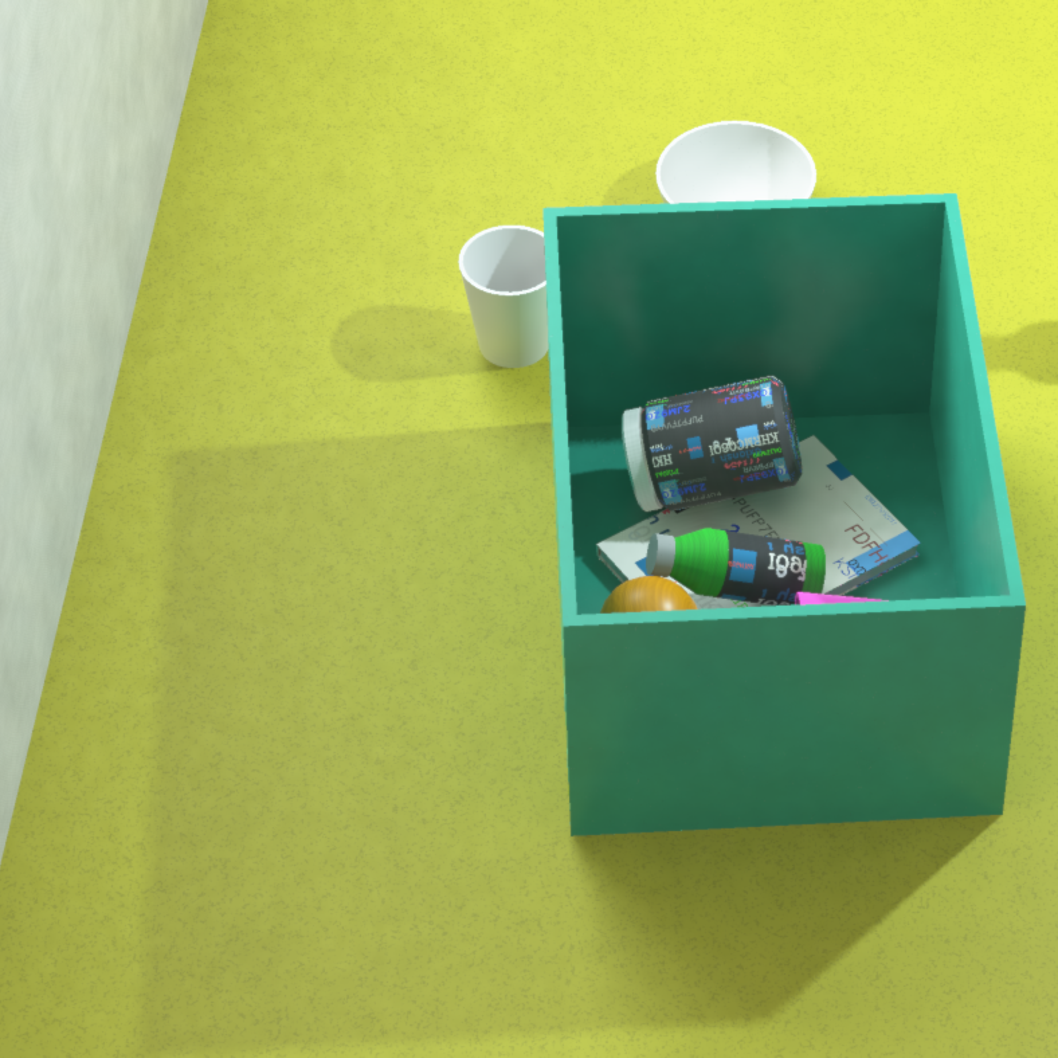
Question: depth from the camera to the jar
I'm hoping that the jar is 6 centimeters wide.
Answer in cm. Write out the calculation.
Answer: True size ~ 8.0 cm
Edge pixels: (700, 392), (722, 499)
Size in pixels = sqrt((722 - 700)**2 + (499 - 392)**2) = 109 px
Focal length ~ 3480 px
Depth = focal length * true size / size in pixels = 3480 * 8.0 / 109 = 255.4 cm
